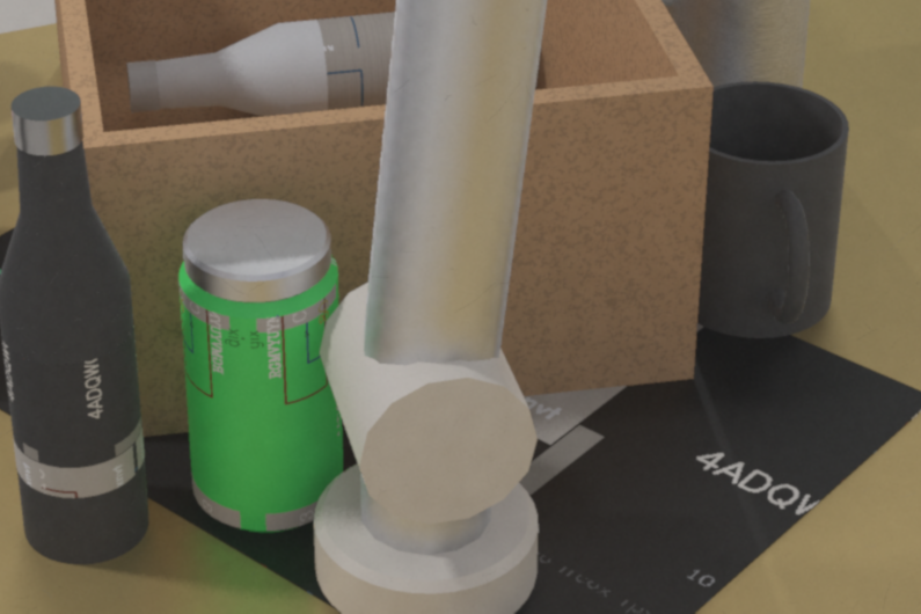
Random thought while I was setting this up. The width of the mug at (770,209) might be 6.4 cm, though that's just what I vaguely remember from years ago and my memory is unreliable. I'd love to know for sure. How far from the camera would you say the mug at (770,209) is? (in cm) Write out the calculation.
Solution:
Actual size ~ 6.9 cm
Edge pixels: (706, 206), (839, 215)
Size in pixels = sqrt((839 - 706)**2 + (215 - 206)**2) = 133 px
Focal length ~ 2380 px
Distance = focal length * actual size / size in pixels = 2380 * 6.9 / 133 = 123.5 cm
